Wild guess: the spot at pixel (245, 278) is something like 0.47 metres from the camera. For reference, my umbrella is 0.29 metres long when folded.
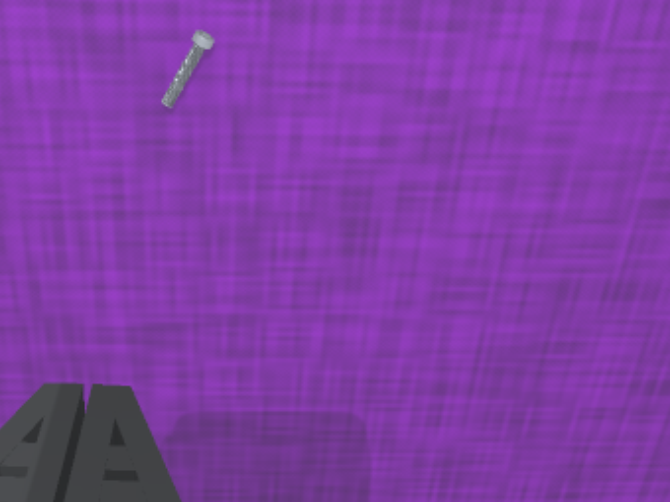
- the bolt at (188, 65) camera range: 0.193 metres
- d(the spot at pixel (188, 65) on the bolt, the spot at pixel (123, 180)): 0.035 metres
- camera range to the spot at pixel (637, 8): 0.202 metres
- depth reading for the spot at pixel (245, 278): 0.231 metres
